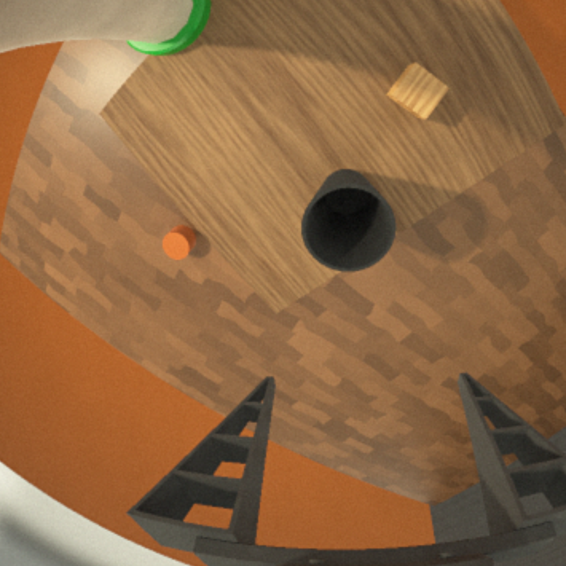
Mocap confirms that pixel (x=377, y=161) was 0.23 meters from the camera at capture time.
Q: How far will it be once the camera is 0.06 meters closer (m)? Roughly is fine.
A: 0.17
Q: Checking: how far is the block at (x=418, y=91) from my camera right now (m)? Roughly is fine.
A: 0.18
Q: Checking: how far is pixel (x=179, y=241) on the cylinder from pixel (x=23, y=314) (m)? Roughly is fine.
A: 1.25
